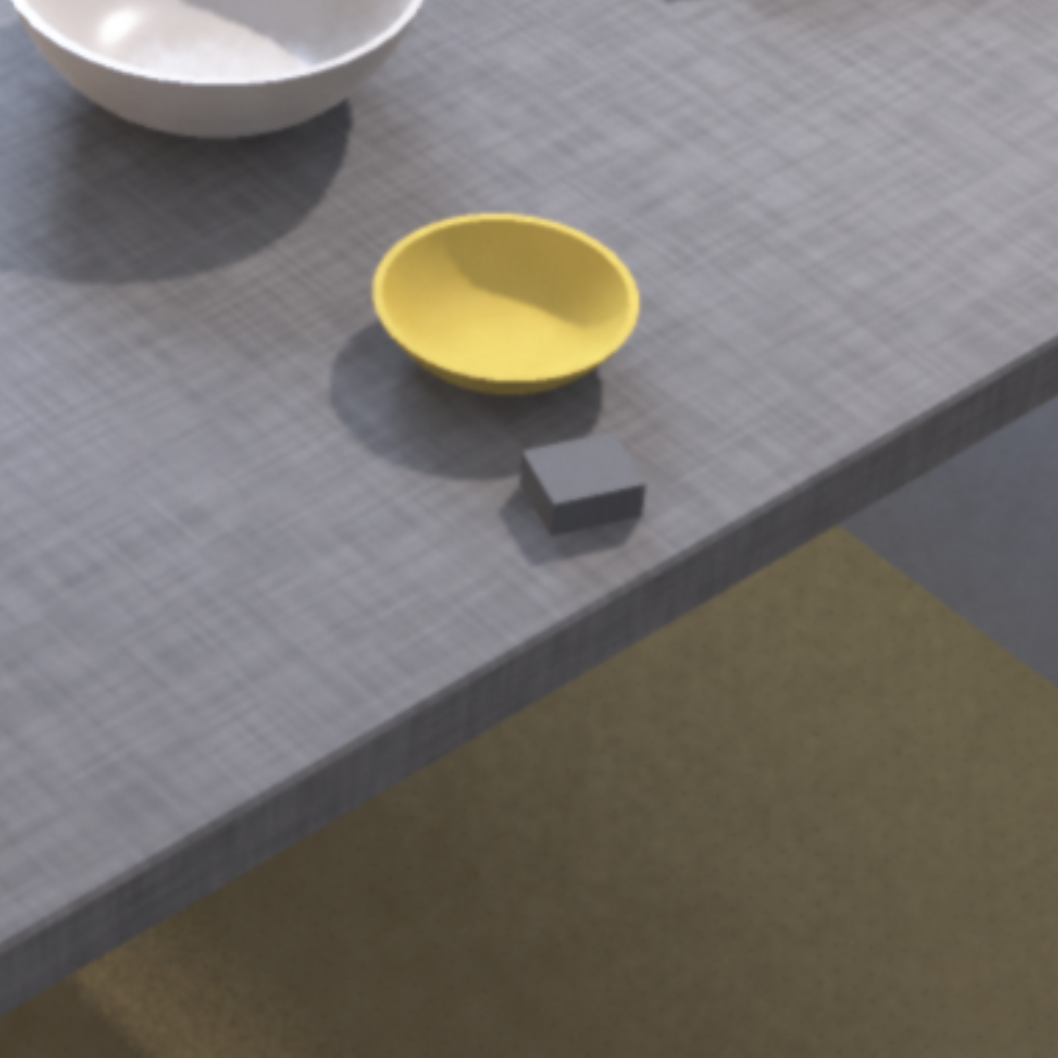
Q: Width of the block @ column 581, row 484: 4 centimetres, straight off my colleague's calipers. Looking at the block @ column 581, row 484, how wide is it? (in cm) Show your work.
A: Actual span = 4.0 cm (your figure)
So the width is 4.0 cm.
